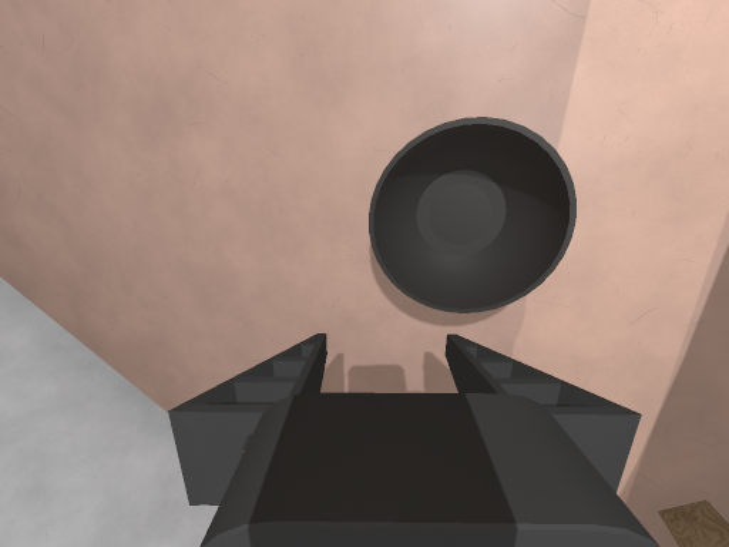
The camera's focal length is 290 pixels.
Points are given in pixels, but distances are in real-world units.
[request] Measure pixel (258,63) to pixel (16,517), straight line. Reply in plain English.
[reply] About 423 mm.
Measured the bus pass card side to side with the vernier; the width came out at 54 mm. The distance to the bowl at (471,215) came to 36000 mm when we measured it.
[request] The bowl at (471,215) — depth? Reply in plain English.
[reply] 36000 mm can't be right. It looks like about 192 mm.
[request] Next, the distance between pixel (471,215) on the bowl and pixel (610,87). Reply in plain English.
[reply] They're about 94 mm apart.
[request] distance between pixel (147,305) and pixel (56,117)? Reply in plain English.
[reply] My estimate is 182 mm.
